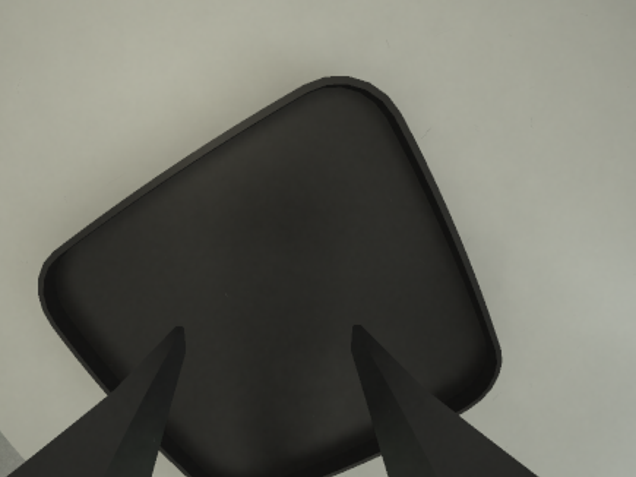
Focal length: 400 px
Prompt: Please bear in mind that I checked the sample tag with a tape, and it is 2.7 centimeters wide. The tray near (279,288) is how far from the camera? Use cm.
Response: 26.5 centimeters

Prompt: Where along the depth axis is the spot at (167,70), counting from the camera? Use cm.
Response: 22.1 centimeters

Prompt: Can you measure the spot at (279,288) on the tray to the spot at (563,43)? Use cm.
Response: 28.4 centimeters

